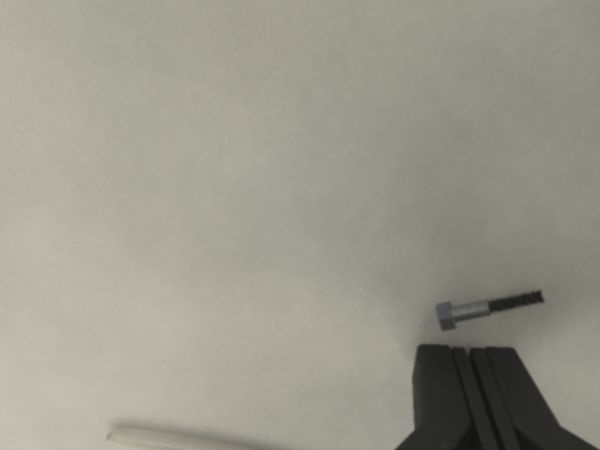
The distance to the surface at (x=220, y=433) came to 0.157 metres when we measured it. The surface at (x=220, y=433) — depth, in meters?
0.157 metres
